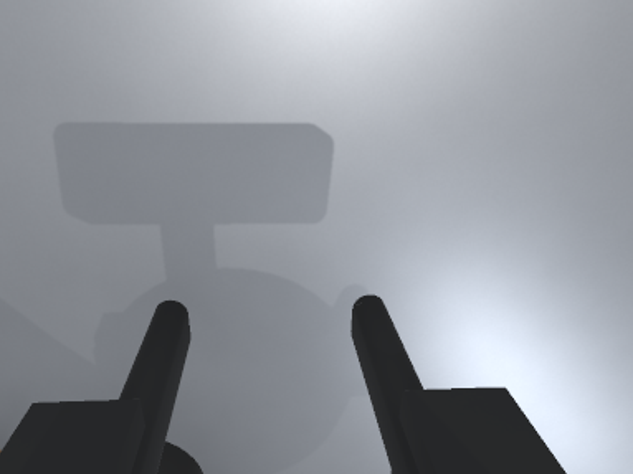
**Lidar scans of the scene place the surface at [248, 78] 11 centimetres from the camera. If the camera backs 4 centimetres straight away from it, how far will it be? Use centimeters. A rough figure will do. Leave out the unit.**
15

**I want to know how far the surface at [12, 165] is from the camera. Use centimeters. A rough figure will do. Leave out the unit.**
11

